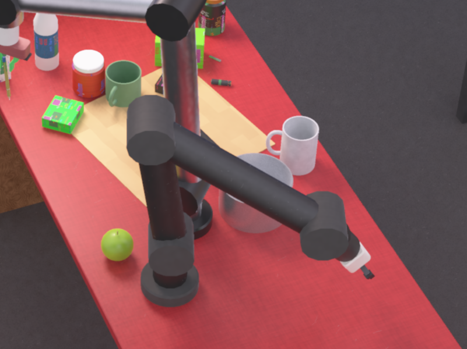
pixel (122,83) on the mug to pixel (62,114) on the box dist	0.16m.
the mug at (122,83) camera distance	4.17m.
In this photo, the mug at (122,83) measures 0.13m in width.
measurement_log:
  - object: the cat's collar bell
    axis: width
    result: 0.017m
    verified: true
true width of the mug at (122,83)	0.13m.
